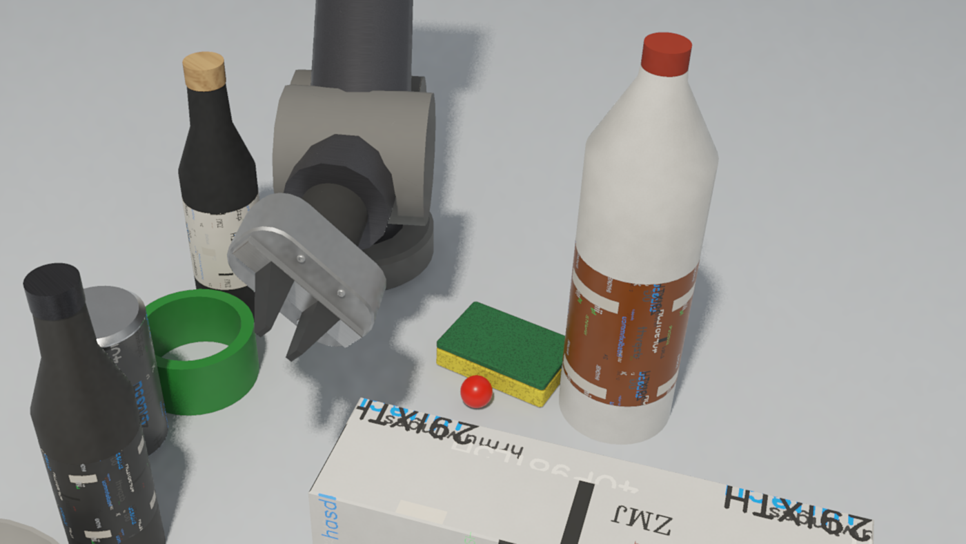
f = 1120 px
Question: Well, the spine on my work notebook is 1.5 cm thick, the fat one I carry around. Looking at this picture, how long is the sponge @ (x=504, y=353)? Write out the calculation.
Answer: Distance from the camera ≈ 89.3 cm
Opposite edges: (448, 328), (560, 374)
Apparent size = sqrt((560 - 448)^2 + (374 - 328)^2) = 121 px
Real size = distance from the camera * apparent size / focal length = 89.3 * 121 / 1120 = 9.6 cm
